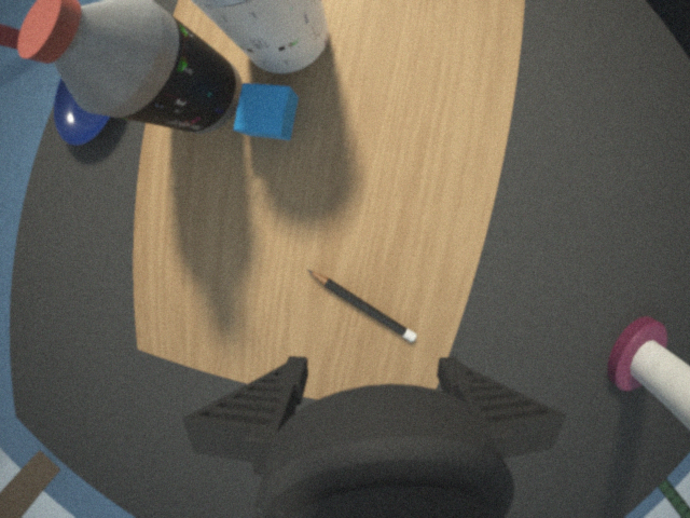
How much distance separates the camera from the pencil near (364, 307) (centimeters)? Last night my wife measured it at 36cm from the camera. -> 36
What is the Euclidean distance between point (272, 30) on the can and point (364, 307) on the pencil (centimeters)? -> 28
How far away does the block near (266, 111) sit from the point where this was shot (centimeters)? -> 28
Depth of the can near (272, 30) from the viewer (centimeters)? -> 20
